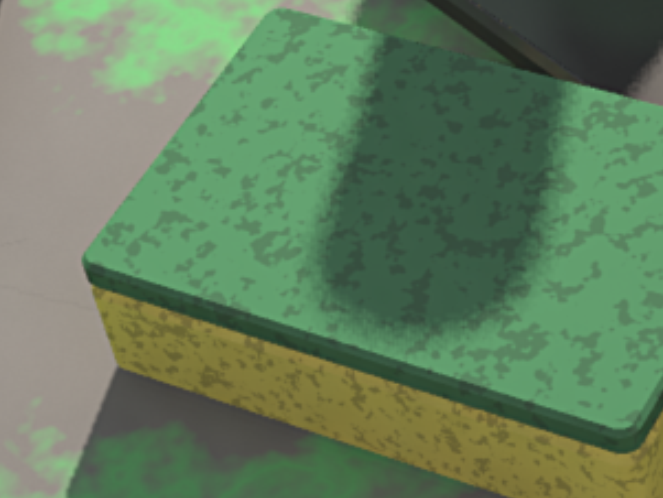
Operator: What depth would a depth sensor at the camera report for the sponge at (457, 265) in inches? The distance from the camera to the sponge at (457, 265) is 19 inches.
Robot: 19 inches
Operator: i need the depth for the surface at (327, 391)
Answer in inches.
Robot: 19.2 inches
